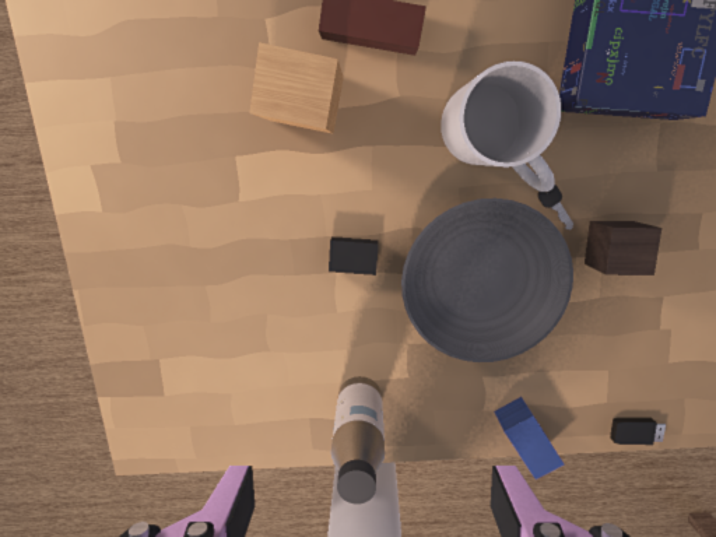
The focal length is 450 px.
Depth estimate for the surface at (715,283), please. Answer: 44.1 cm
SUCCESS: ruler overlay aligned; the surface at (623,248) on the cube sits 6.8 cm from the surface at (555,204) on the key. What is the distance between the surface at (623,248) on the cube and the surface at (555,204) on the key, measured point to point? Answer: 6.8 cm
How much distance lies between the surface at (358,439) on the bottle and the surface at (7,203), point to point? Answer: 140.7 cm
